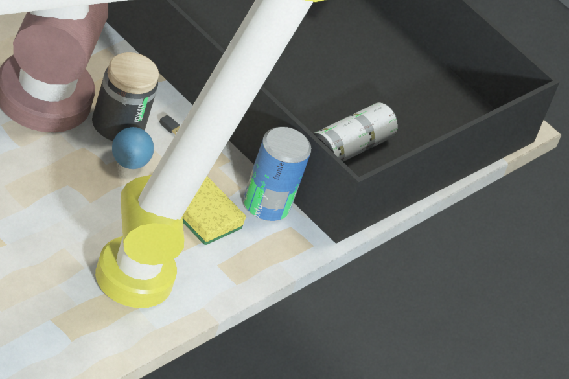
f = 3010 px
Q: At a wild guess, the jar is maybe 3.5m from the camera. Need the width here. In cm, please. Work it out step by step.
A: Distance: about 406.0 cm
Edges: (100, 90), (151, 104)
Span in the image = sqrt((151 - 100)^2 + (104 - 90)^2) = 53 px
Physical span = distance * span in the image / focal length = 406.0 * 53 / 3010 = 7.1 cm
